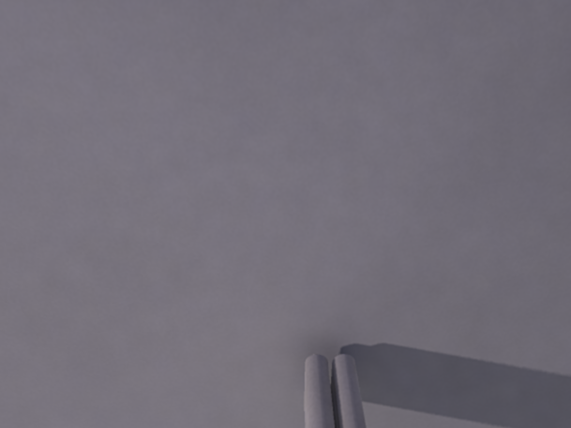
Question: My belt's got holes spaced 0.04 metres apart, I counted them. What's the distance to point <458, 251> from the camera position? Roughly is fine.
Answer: approximately 0.1 metres

